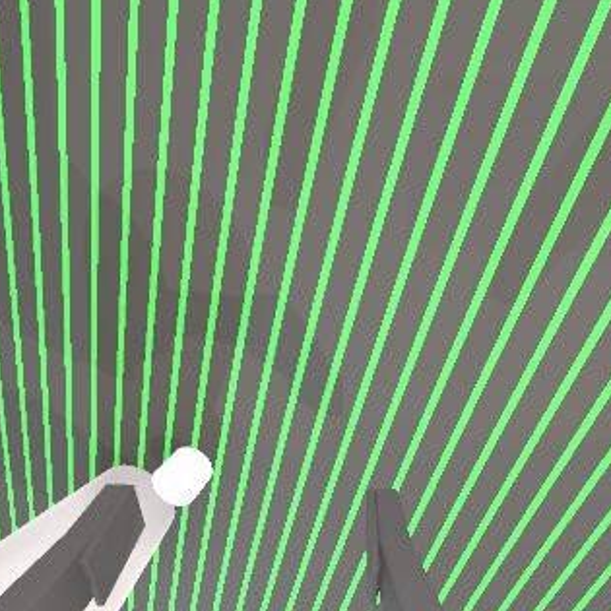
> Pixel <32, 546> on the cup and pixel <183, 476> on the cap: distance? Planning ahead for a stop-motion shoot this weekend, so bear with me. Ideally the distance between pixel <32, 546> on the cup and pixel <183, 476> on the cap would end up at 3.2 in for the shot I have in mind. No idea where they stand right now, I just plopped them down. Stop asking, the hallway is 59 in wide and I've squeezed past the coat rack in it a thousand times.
2.5 in
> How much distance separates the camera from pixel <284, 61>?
6.5 in
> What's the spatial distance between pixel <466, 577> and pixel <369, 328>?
5.3 in
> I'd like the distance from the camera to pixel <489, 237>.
6.2 in
